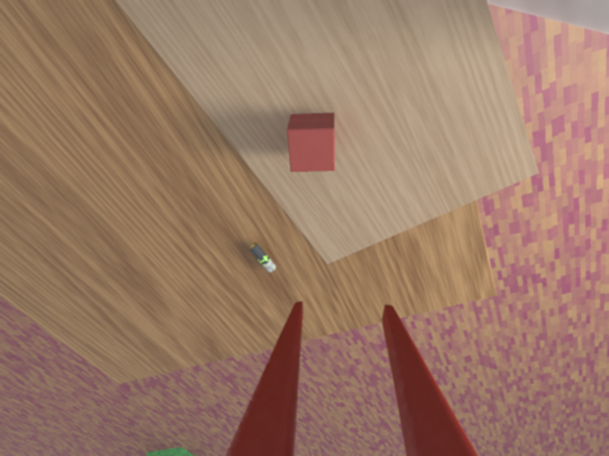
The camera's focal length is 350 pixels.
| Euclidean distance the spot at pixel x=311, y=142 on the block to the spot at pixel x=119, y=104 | 22.4 centimeters |
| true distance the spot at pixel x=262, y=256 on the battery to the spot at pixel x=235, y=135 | 17.7 centimeters |
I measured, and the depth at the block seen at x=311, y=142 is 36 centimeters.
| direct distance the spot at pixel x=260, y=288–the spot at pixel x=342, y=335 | 150.1 centimeters |
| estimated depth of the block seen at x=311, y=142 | 36 centimeters |
